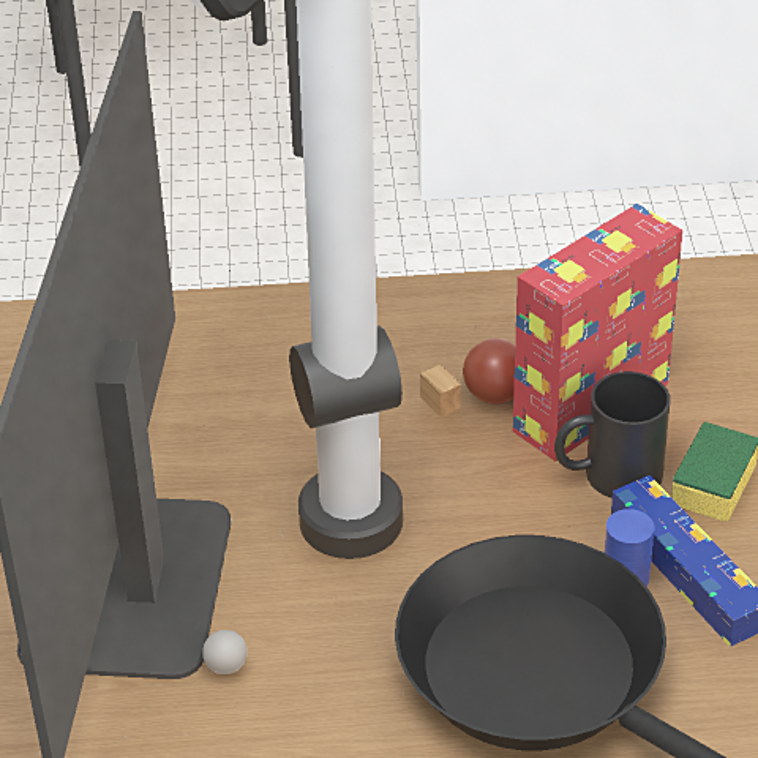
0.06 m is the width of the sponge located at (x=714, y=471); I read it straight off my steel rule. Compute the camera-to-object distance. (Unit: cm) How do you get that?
Physical size = 6.0 cm (from the question)
Endpoints: (686, 455), (744, 484)
Apparent size = √((744 - 686)² + (484 - 455)²) = 65 px
Focal length ≈ 2090 px
Depth = focal length · physical size / apparent size = 2090 · 6.0 / 65 = 192.9 cm
